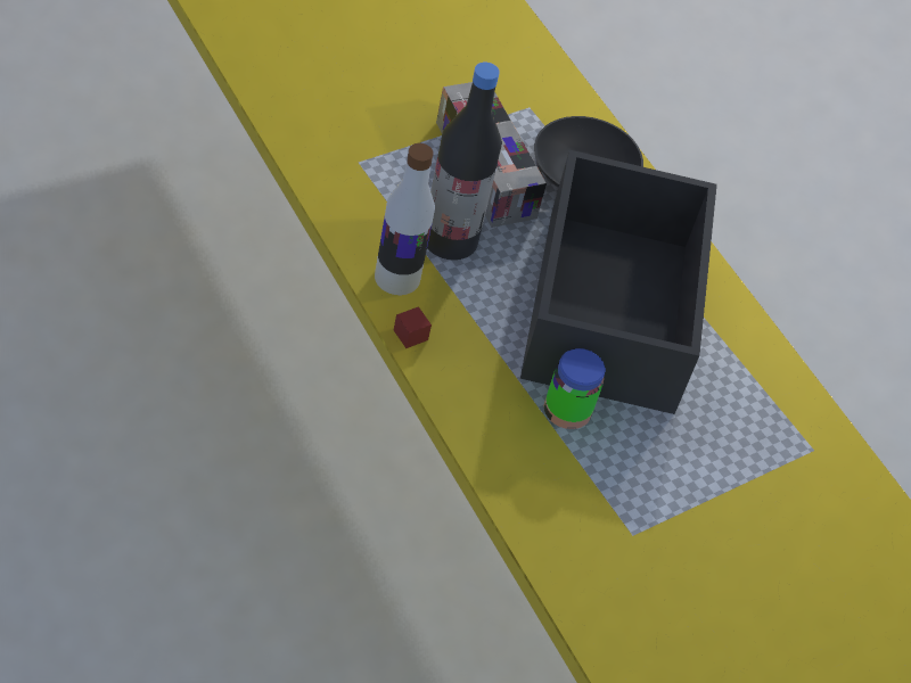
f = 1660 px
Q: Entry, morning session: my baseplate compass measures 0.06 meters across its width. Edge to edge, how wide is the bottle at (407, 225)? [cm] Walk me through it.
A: Distance from the camera ≈ 204.3 cm
Edges: (385, 214), (430, 223)
Apparent size = √((430 − 385)² + (223 − 214)²) = 46 px
True size = distance from the camera × apparent size ÷ focal length = 204.3 × 46 ÷ 1660 = 5.7 cm
